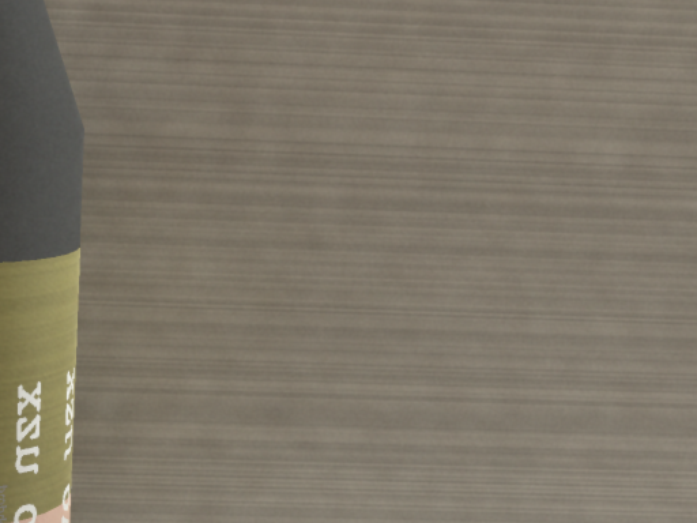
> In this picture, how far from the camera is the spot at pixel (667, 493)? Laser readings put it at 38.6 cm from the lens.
38.6 cm, as you mentioned.
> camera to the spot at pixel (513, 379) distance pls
37.7 cm.
